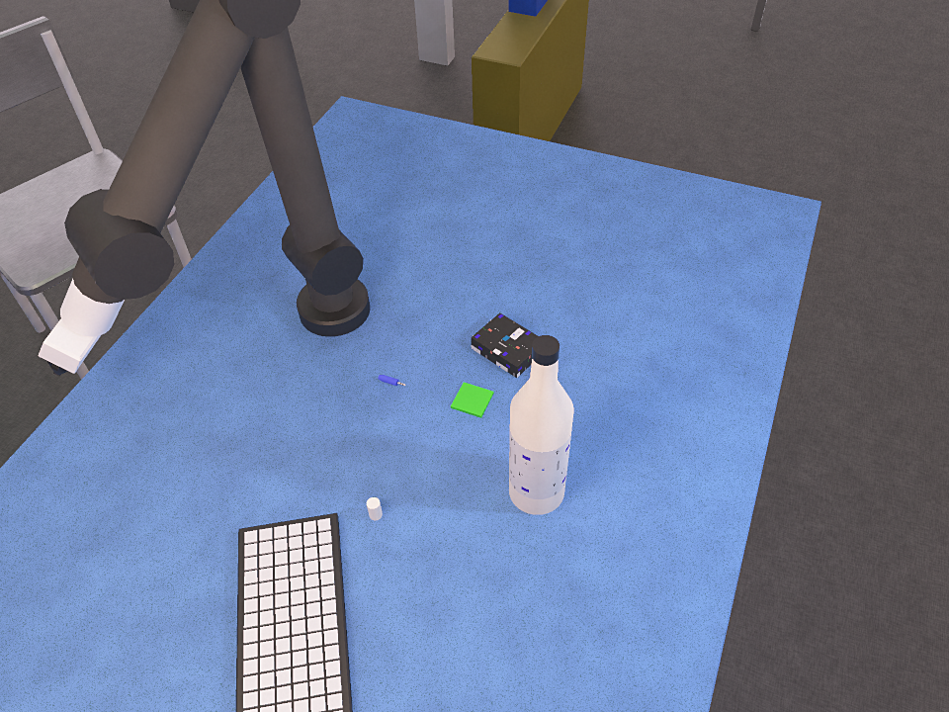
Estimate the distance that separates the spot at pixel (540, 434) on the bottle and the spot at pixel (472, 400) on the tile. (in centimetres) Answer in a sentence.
The Euclidean distance from the spot at pixel (540, 434) on the bottle to the spot at pixel (472, 400) on the tile measures 27.6 centimeters.
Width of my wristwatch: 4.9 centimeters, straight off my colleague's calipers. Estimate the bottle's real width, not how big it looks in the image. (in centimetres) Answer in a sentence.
The bottle has a width of 7.2 centimeters.
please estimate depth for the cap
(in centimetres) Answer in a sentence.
The distance from the camera to the cap is 107.6 centimeters.
